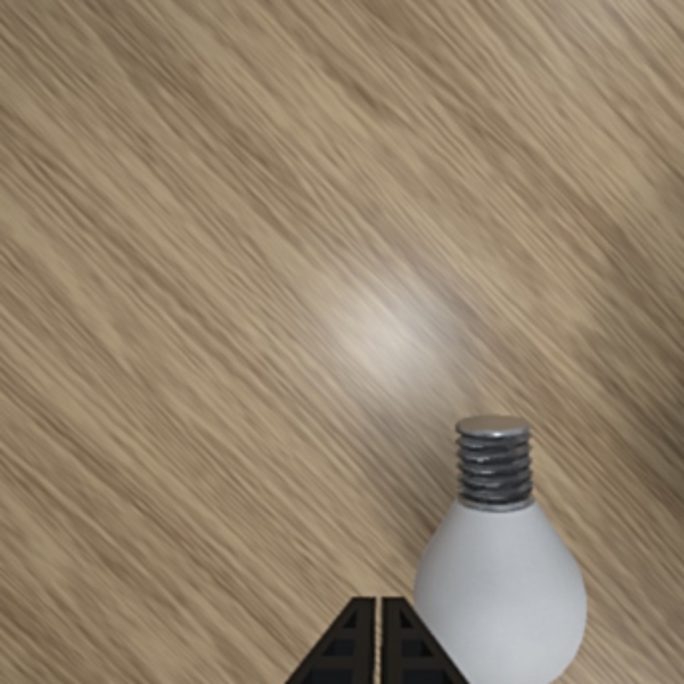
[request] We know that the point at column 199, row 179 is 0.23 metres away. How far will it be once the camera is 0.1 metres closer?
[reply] 0.13 metres
